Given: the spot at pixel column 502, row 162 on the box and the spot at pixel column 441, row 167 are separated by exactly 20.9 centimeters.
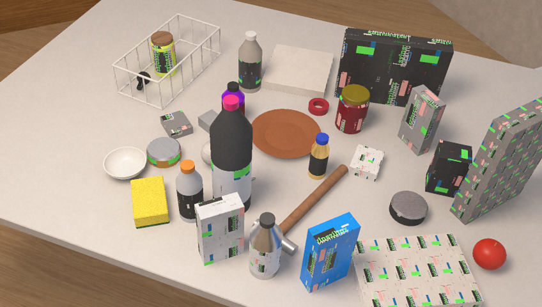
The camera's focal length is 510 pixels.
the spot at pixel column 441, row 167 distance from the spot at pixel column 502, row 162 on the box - 20.9 centimeters.
